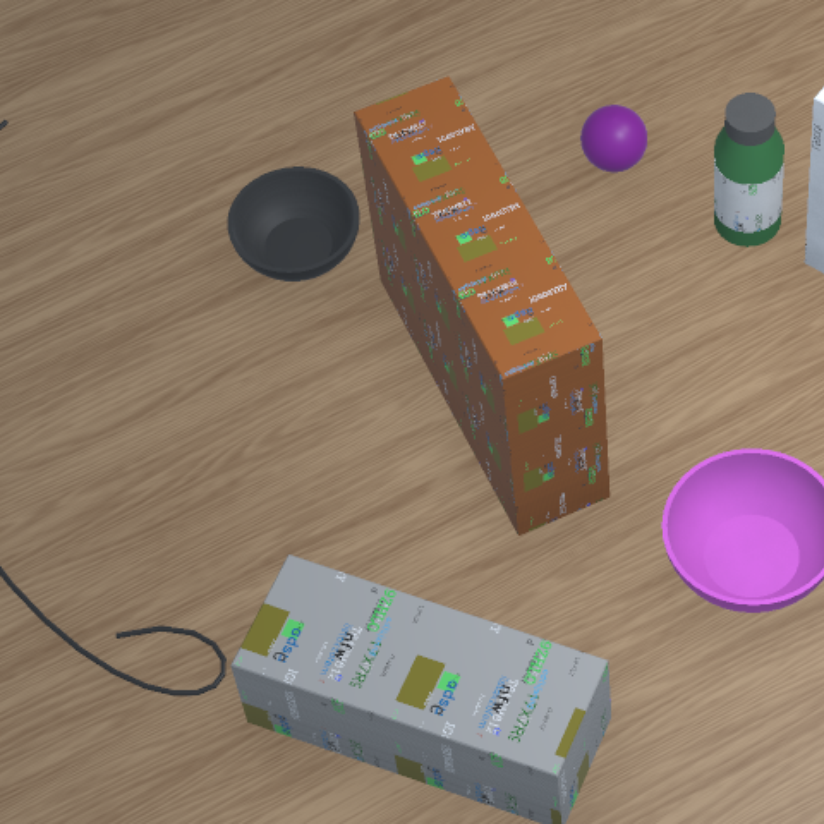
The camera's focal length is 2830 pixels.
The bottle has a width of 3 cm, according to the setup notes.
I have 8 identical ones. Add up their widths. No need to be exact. 24 cm
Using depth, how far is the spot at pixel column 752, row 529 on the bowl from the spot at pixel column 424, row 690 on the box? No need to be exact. roughly 17 cm
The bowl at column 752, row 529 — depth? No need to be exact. roughly 122 cm
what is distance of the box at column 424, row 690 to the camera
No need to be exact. roughly 112 cm
